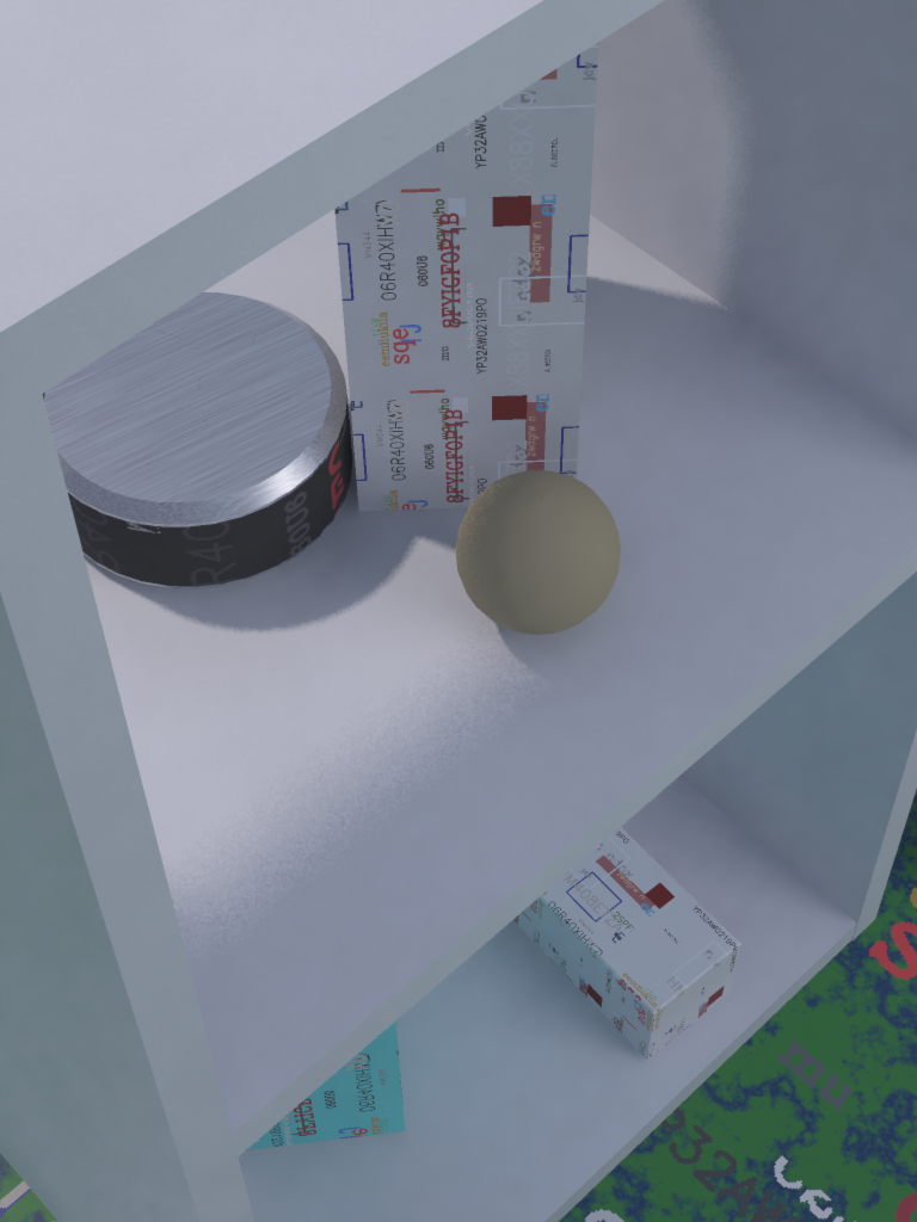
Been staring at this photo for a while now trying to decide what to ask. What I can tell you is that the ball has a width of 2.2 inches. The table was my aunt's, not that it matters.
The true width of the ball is 2.2 inches.
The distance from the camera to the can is 28.1 inches.
